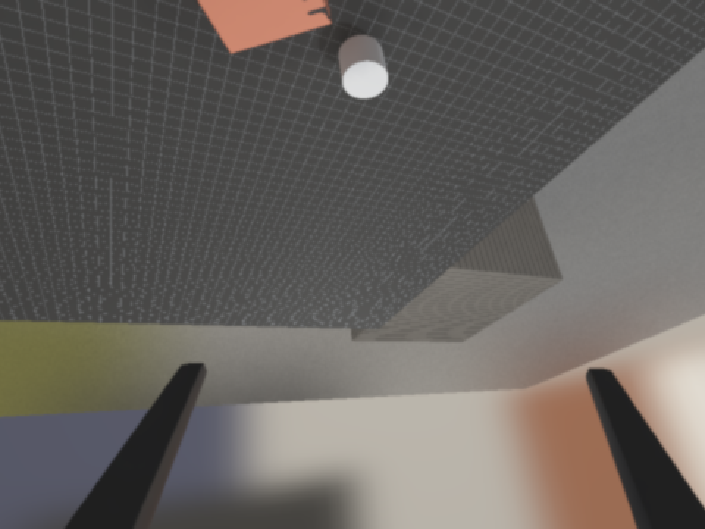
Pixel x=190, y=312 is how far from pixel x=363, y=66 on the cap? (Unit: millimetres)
439 millimeters
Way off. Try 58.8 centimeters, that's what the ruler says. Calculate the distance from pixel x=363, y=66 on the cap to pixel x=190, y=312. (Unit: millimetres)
588 millimeters
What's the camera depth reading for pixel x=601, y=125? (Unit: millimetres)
523 millimeters
